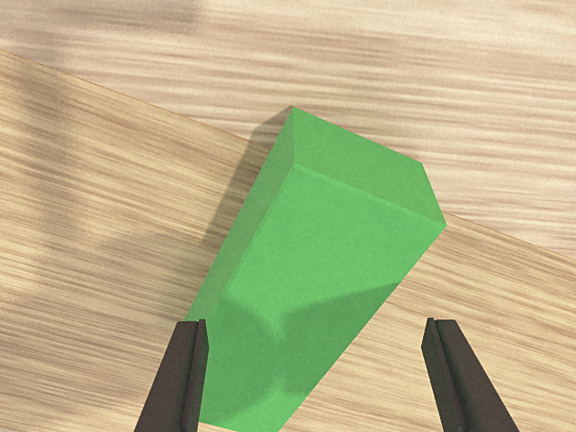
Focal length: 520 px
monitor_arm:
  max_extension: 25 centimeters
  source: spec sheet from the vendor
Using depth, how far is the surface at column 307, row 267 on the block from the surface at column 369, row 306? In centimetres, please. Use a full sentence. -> The 3D distance between the surface at column 307, row 267 on the block and the surface at column 369, row 306 comes to 2.6 centimeters.
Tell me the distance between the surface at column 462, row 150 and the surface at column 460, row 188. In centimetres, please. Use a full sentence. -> The 3D distance between the surface at column 462, row 150 and the surface at column 460, row 188 comes to 1.6 centimeters.
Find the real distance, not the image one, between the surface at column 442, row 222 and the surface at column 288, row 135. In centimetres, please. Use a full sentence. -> Going straight from the surface at column 442, row 222 to the surface at column 288, row 135 covers 5.2 centimeters.
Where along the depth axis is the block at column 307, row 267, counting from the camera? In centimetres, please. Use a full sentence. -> The z-distance from the camera to the block at column 307, row 267 is 15.9 centimeters.
